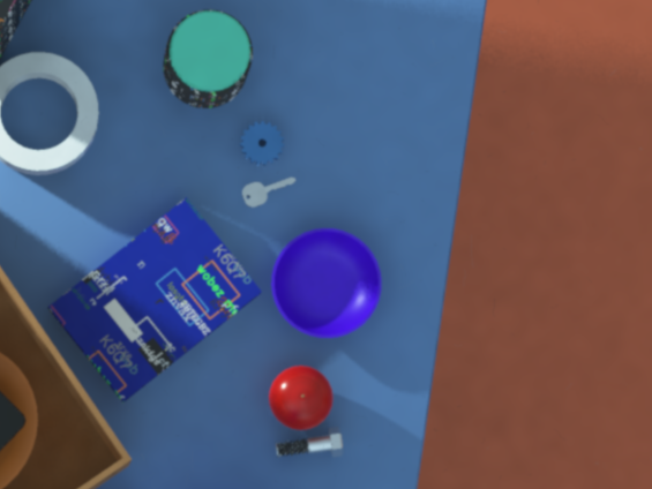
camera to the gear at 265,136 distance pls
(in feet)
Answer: About 16 ft from the camera.
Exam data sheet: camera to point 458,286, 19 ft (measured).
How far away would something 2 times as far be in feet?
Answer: That would be 38 ft.
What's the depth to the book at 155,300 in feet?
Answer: 17 ft.
